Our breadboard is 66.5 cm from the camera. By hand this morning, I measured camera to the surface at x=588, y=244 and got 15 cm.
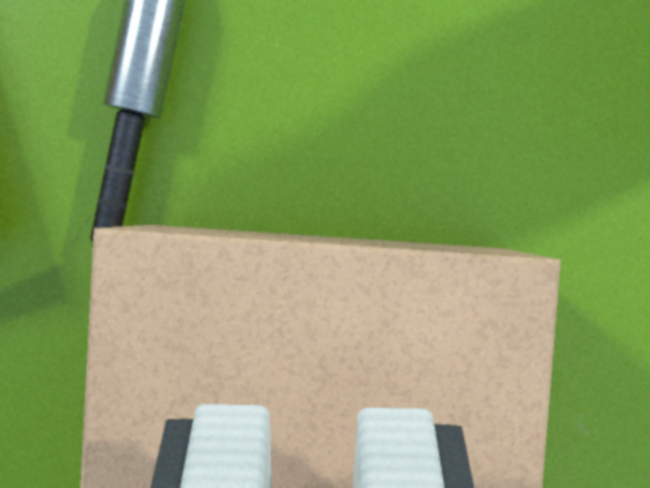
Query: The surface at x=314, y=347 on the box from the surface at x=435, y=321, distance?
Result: approx. 1.9 cm
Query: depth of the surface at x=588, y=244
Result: 15 cm
